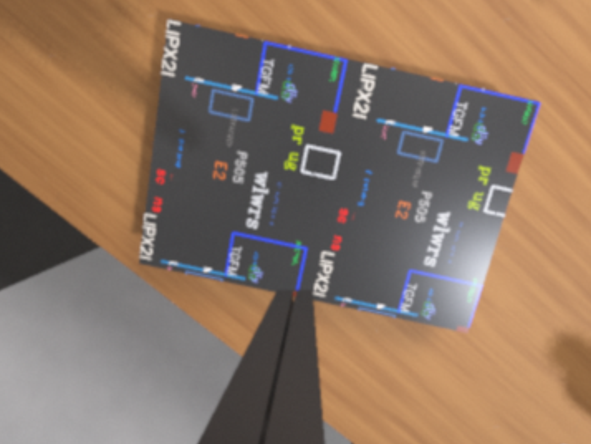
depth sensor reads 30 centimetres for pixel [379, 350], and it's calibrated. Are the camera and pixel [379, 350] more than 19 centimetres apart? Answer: Yep
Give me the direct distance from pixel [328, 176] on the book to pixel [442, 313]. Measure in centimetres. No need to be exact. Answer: 14
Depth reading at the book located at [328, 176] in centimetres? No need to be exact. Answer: 24
